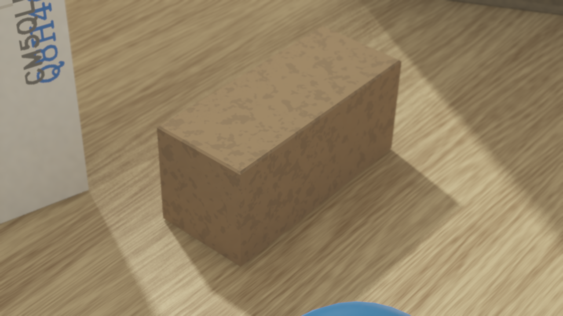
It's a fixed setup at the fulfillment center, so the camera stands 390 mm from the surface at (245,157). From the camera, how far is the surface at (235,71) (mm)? Roughly 532 mm.
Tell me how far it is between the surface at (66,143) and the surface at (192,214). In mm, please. Roughly 64 mm.
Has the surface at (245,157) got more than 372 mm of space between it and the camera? Yes.
